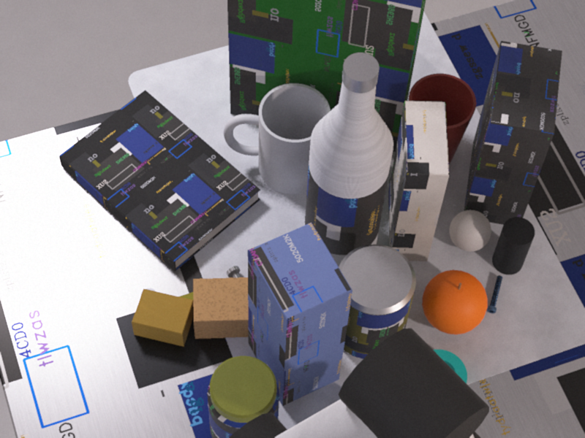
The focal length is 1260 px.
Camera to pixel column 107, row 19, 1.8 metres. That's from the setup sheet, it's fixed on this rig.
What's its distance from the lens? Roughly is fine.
1.8 metres
